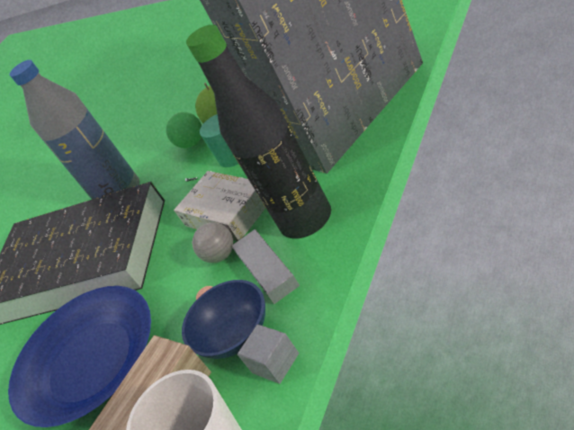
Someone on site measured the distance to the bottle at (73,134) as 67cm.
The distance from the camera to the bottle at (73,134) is 67cm.
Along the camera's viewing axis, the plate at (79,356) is 58.8cm out.
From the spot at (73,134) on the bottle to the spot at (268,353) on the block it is 31.9cm.
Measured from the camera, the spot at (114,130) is 84.7cm away.
